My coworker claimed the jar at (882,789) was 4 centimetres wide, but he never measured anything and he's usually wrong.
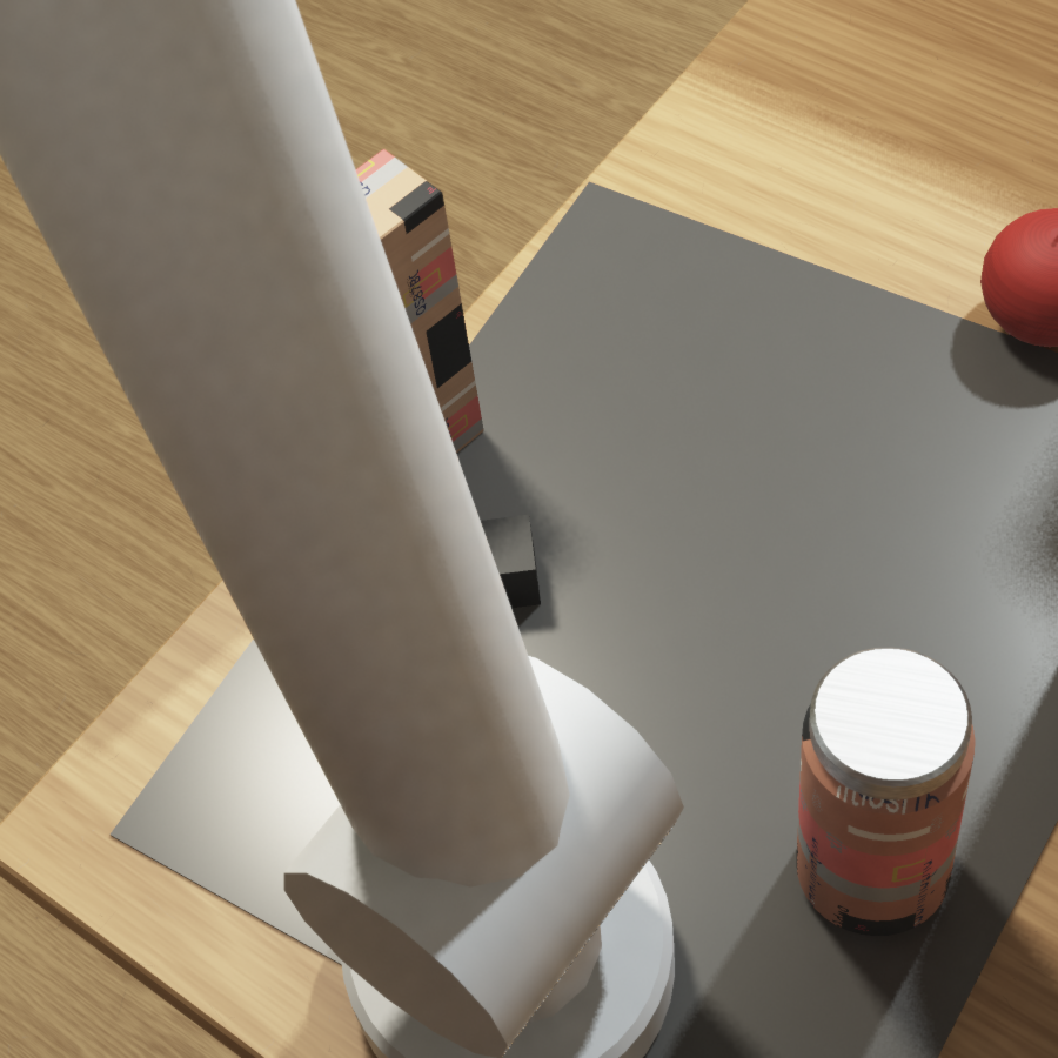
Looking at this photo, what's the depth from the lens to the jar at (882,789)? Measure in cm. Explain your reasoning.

Actual span ≈ 6.3 cm
Opposite edges: (800, 784), (965, 798)
Span in the image = sqrt((965 - 800)^2 + (798 - 784)^2) = 166 px
Focal length ≈ 2110 px
Distance = focal length * actual span / span in the image = 2110 * 6.3 / 166 = 80.1 cm
